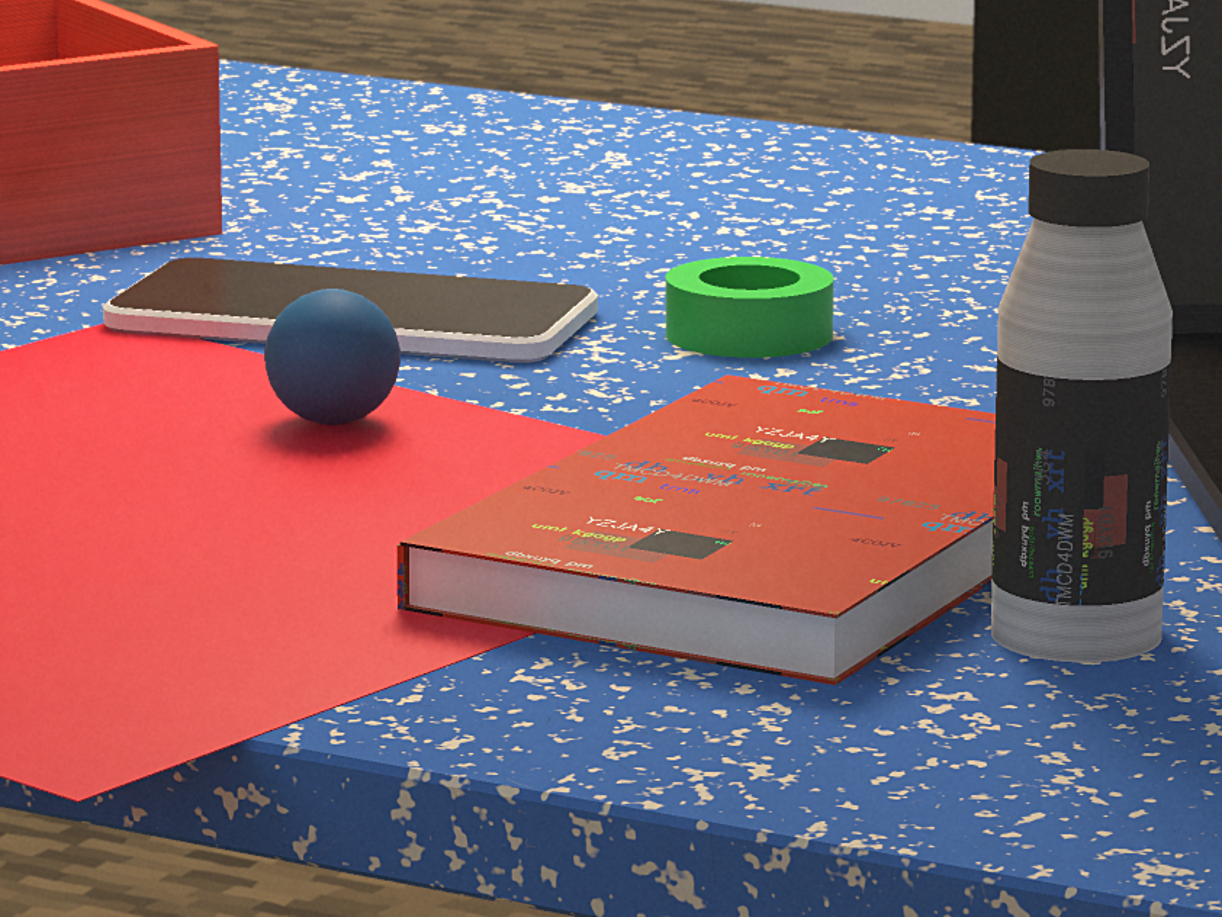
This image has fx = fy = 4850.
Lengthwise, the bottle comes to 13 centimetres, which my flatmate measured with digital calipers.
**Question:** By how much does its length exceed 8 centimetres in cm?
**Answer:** That comes to 5 centimetres.

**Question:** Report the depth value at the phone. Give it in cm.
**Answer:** 155 centimetres.

